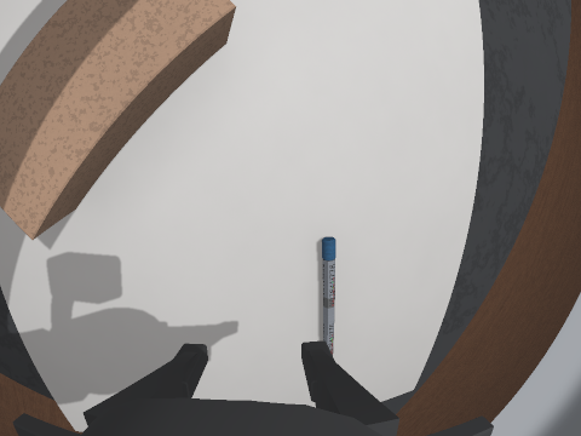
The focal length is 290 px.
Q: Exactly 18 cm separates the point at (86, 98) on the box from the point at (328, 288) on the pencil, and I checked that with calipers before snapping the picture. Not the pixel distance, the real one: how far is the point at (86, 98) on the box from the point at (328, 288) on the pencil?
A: 18 cm
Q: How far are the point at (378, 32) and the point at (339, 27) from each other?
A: 2.9 cm
